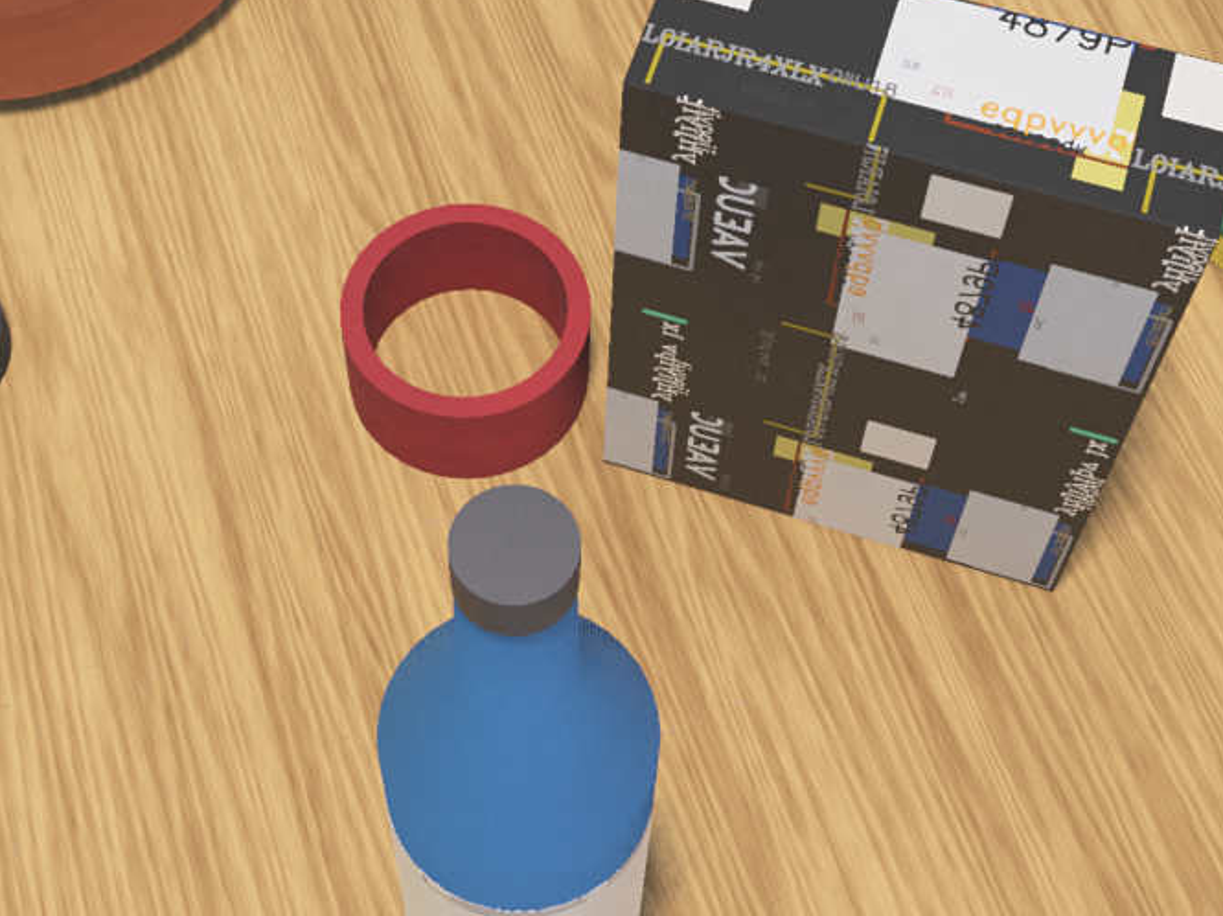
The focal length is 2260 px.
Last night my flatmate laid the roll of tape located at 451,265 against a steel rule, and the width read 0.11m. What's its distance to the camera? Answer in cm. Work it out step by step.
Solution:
Real size = 11.0 cm (as stated)
Endpoints: (342, 342), (589, 342)
Size in pixels = 589 − 342 = 247 px
Distance = focal length × real size / size in pixels = 2260 × 11.0 / 247 = 100.6 cm
